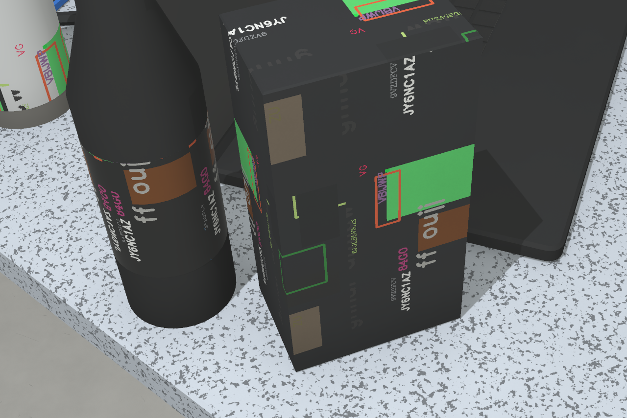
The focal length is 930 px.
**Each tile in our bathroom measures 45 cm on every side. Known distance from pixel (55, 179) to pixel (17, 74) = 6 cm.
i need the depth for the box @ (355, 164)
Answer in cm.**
31

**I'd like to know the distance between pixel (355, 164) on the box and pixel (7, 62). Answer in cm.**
24

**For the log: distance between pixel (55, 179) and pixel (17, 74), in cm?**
6

